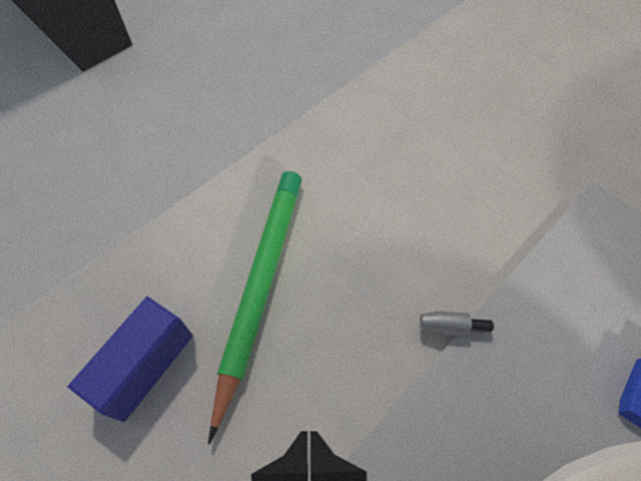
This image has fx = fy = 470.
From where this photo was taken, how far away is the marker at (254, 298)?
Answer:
20.8cm
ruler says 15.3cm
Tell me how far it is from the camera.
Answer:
15.3cm
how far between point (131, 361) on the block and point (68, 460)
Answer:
3.8cm
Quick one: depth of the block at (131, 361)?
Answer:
13.1cm
